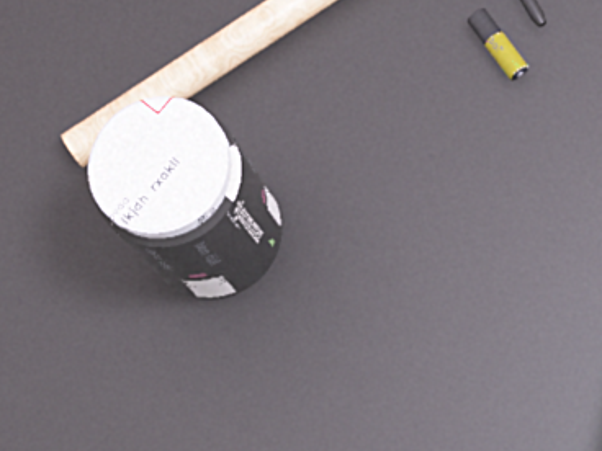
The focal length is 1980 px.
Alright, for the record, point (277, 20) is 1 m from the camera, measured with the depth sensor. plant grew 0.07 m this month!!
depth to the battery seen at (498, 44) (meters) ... 0.98
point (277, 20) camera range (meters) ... 1
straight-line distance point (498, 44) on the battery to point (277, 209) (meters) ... 0.14
